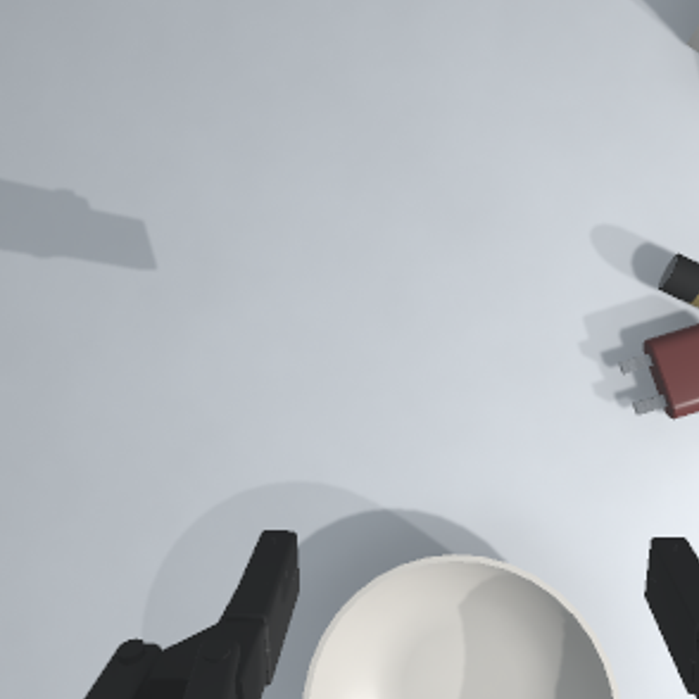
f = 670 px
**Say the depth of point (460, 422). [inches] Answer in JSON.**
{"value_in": 13.9}

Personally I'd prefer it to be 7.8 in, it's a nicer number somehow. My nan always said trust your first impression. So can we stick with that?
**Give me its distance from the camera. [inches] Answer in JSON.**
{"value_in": 13.9}

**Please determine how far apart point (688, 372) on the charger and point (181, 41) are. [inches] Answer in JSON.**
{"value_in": 13.2}

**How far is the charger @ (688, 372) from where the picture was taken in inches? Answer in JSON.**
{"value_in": 12.5}

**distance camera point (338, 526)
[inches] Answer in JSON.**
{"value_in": 14.3}

